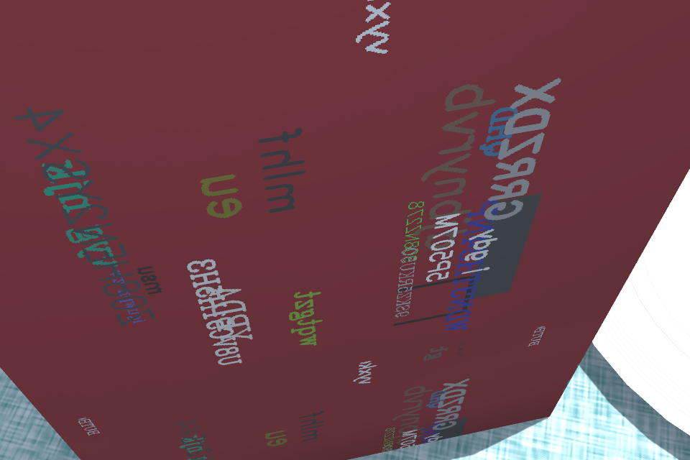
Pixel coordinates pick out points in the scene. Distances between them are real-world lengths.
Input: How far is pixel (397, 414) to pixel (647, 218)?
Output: A string stretched from pixel (397, 414) to pixel (647, 218) would measure 10.6 centimetres.
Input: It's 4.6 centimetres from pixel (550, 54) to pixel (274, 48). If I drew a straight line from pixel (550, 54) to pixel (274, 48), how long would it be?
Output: A straight line from pixel (550, 54) to pixel (274, 48) would be 4.6 centimetres long.
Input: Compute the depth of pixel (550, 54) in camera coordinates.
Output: The z-distance from the camera to pixel (550, 54) is 12.8 centimetres.
